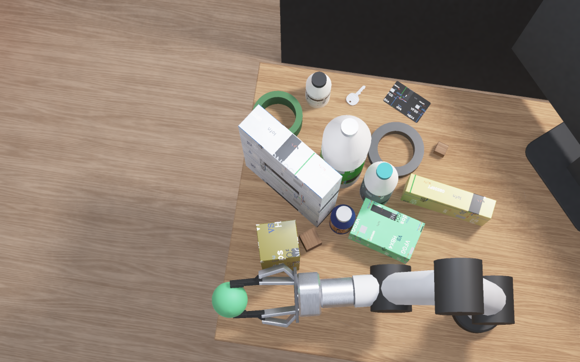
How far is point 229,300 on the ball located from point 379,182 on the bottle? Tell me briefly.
About 0.35 metres.

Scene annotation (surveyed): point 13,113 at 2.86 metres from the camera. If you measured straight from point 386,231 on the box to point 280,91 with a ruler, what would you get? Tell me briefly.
Straight line: 0.36 metres.

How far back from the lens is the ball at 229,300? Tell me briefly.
1.68 metres from the camera.

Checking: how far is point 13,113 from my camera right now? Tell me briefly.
2.86 metres.

